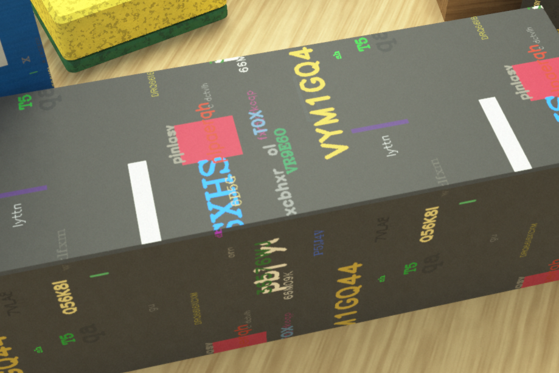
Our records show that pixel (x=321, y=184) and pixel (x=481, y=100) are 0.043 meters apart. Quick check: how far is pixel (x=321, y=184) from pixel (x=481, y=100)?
0.043 meters.
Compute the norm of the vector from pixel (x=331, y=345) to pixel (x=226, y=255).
0.046 meters.
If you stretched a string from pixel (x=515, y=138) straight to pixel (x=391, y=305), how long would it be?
0.052 meters.
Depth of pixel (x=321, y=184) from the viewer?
0.193 meters.
